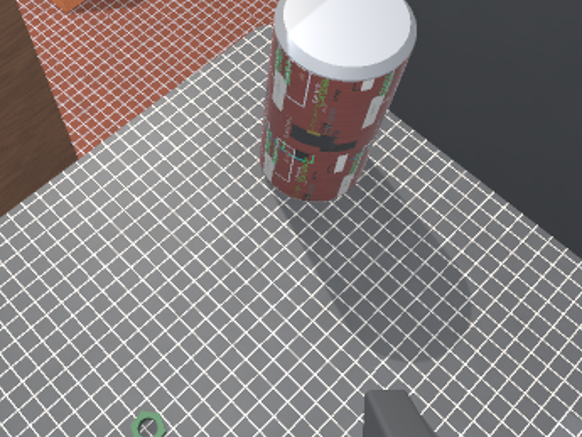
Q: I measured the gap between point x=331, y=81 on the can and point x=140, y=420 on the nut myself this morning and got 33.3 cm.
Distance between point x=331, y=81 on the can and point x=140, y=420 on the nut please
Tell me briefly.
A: 33.3 cm
